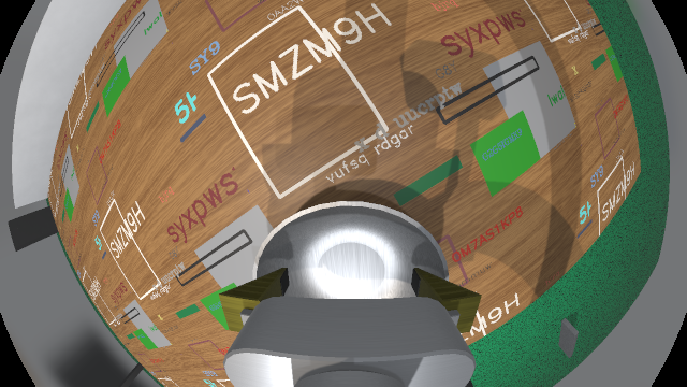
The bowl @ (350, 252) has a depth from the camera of 0.187 m.
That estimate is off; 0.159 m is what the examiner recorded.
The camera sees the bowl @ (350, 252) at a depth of 0.159 m.
